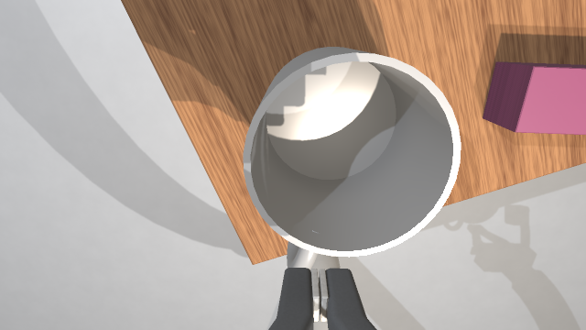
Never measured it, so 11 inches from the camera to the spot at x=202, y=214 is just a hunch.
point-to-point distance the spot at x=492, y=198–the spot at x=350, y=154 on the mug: 35 inches.
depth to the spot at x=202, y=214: 37 inches.
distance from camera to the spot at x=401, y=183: 7 inches.
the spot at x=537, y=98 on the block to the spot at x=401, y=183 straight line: 3 inches.
